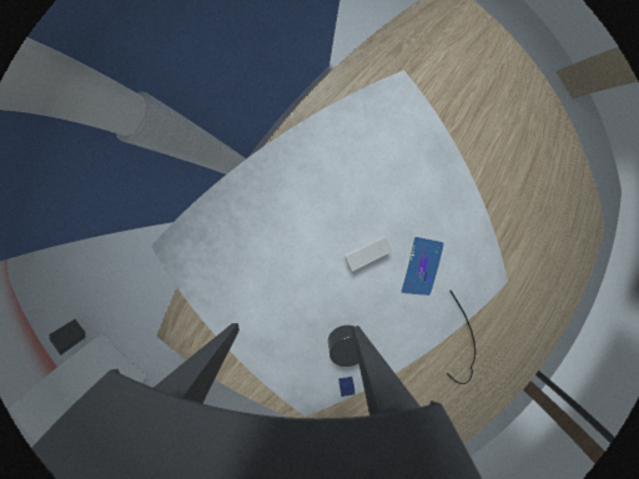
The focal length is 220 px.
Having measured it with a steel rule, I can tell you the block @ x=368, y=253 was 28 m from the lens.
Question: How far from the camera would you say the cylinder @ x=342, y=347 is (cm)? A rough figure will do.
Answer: Around 28 cm

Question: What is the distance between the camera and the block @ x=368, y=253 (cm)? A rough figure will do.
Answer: I think there's been a mix-up: it looks like 28 cm, not 28 m.

